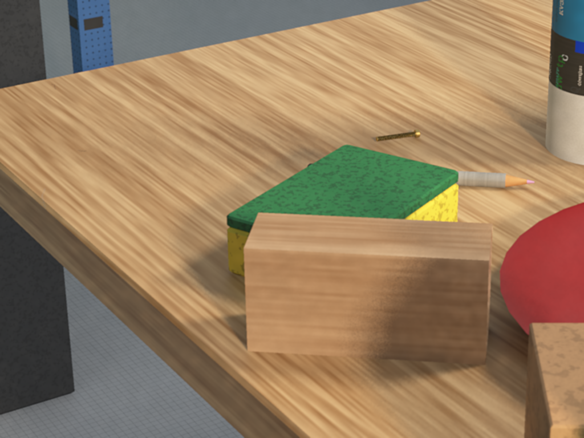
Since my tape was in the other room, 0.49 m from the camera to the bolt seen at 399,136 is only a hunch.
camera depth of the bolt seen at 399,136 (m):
0.918
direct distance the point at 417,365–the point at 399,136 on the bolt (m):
0.256
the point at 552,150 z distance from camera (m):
0.895
